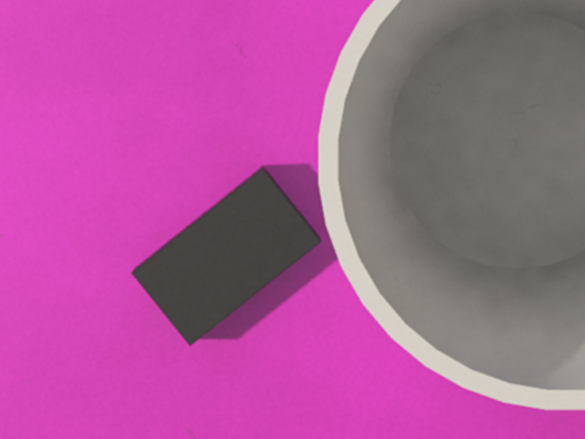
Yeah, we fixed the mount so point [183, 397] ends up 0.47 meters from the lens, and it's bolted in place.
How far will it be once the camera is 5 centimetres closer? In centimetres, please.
42
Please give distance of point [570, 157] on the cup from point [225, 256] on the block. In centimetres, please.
6.7
